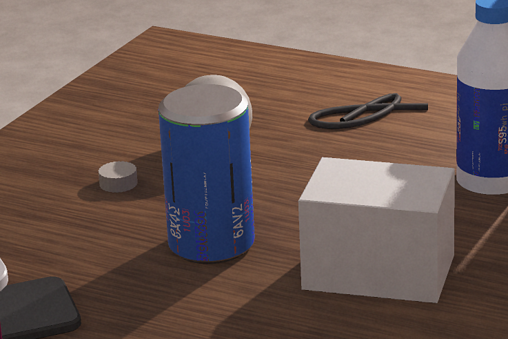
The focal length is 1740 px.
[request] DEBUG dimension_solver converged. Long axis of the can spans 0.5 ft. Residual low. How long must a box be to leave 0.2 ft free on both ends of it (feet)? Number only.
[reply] 0.9
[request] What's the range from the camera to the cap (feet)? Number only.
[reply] 5.3
